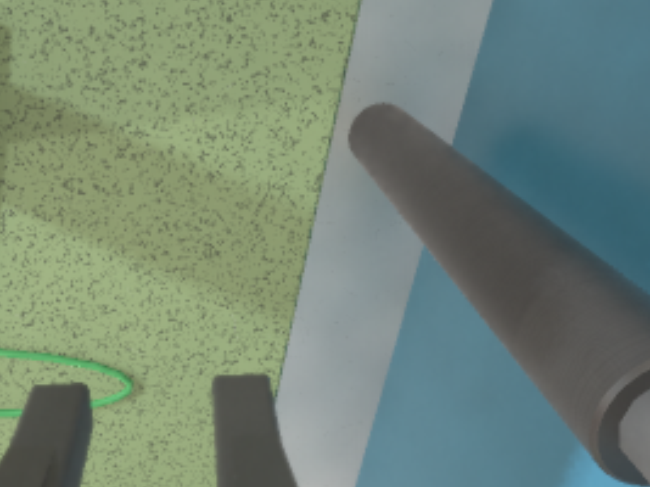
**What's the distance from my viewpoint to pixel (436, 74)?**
It's 98.4 centimetres away.

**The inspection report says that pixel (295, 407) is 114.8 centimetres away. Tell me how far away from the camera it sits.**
The answer is 114.8 centimetres.

